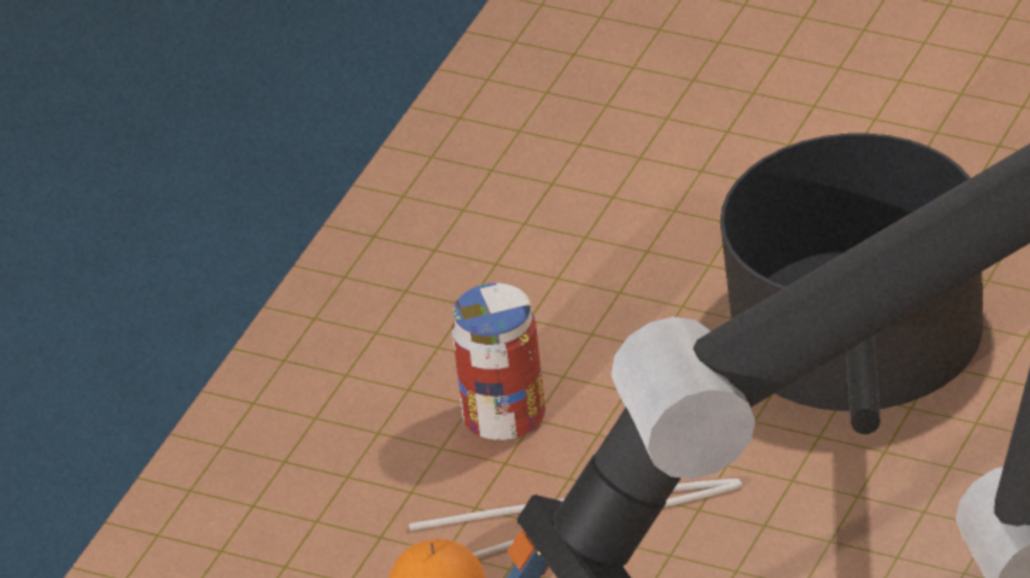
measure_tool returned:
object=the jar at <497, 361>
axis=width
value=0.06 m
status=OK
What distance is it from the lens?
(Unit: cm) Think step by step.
True size = 6.0 cm (given)
Opposite edges: (457, 366), (539, 357)
Size in pixels = sqrt((539 - 457)**2 + (366 - 357)**2) = 82 px
Focal length ~ 5970 px
Distance from the camera = focal length * true size / size in pixels = 5970 * 6.0 / 82 = 436.8 cm
